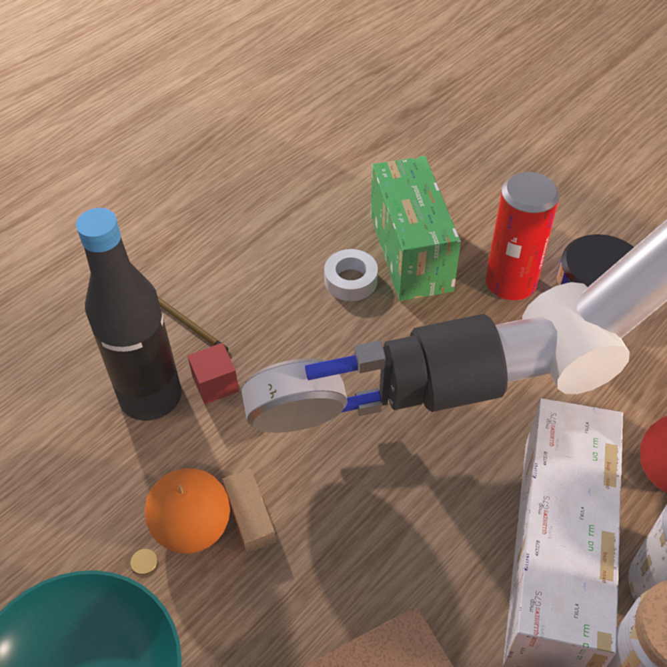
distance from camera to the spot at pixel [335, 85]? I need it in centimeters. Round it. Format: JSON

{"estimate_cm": 114}

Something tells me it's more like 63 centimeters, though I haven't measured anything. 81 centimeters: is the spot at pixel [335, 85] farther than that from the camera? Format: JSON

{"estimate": true}

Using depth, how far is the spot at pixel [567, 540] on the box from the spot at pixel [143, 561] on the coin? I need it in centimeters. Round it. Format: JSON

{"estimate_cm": 34}

